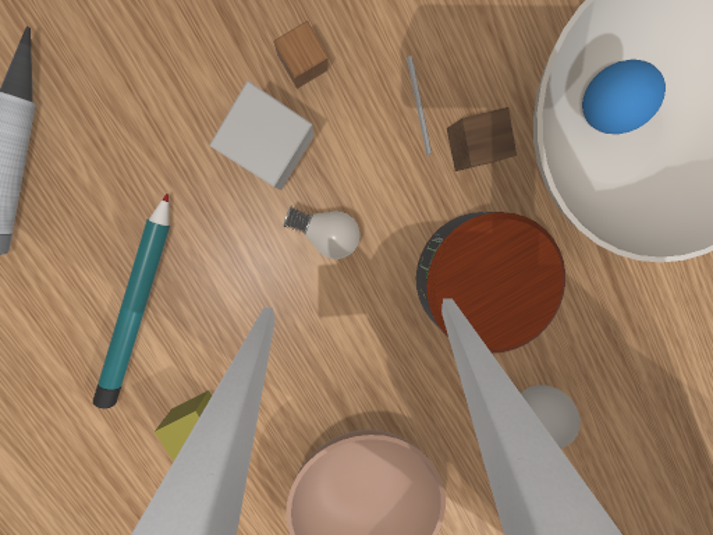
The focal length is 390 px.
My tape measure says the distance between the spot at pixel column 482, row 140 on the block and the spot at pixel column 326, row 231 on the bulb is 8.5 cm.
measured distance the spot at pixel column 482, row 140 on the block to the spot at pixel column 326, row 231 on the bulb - 8.5 cm
